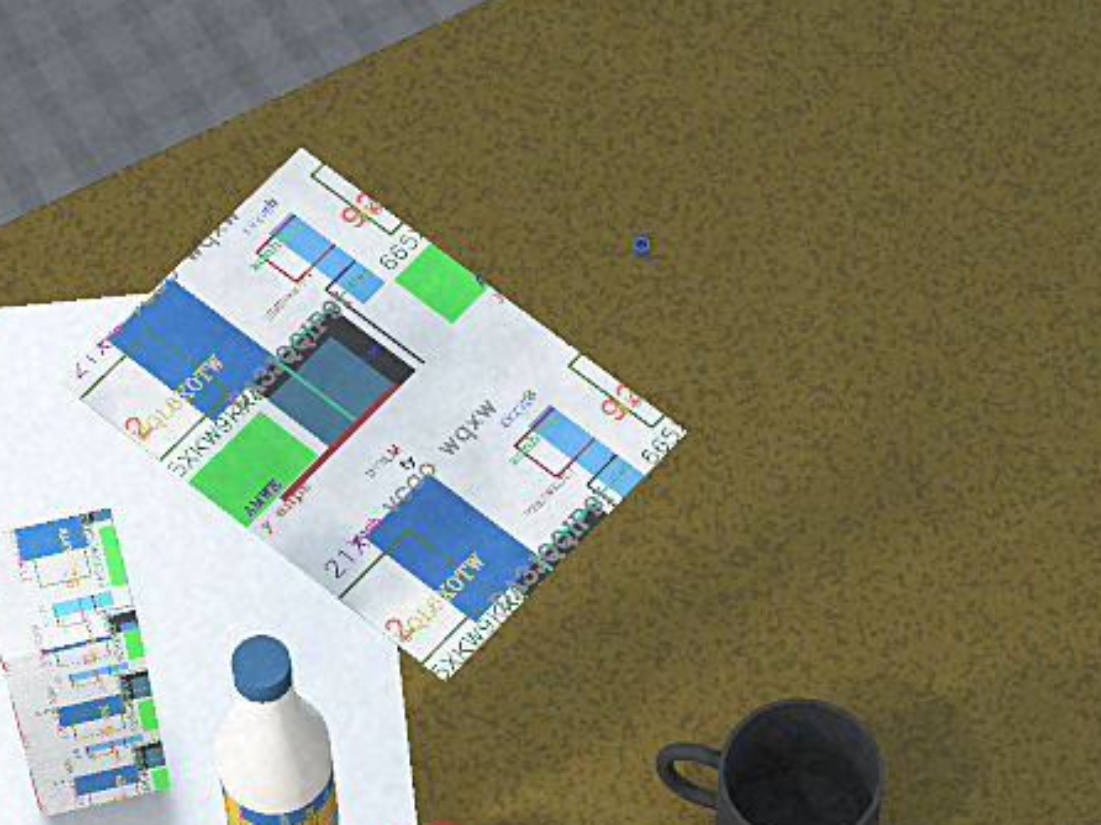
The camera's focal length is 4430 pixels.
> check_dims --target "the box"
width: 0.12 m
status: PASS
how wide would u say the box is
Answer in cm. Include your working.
Actual size ~ 12.0 cm (given)
There's nothing to calculate: the width is 12.0 cm.
